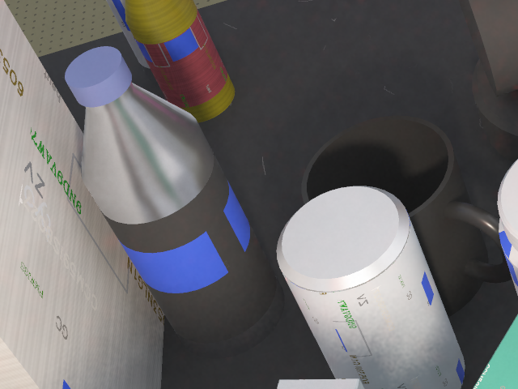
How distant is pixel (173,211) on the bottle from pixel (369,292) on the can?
12.6 cm.
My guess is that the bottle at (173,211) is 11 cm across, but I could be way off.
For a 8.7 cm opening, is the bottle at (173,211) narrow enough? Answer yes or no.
Yes.
